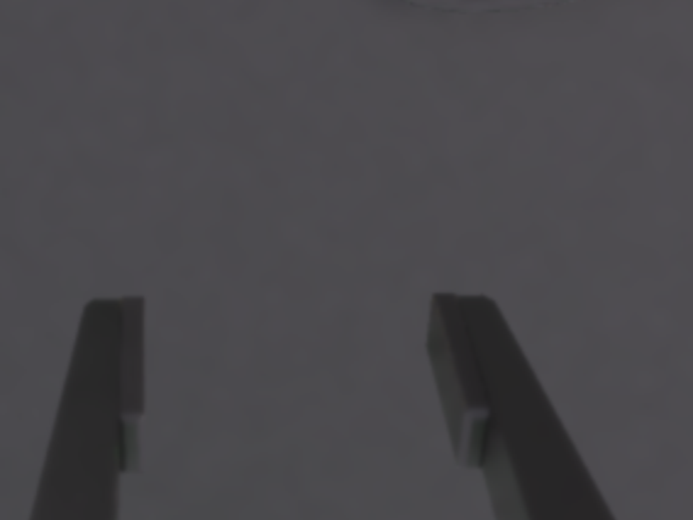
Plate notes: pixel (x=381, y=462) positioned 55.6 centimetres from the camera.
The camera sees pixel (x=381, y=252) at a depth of 49.7 centimetres.
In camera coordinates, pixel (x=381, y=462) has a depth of 55.6 centimetres.
